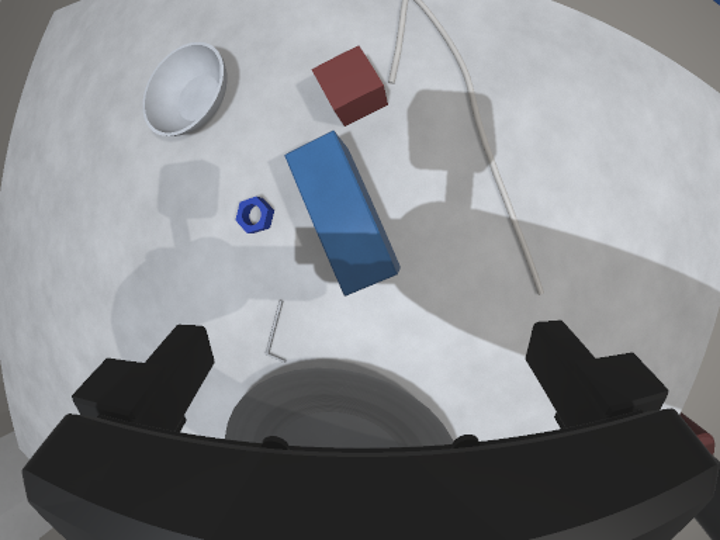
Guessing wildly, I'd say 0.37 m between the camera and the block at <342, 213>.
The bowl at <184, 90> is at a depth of 0.27 m.
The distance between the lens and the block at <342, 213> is 0.21 m.
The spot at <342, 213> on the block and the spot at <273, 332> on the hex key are 0.12 m apart.
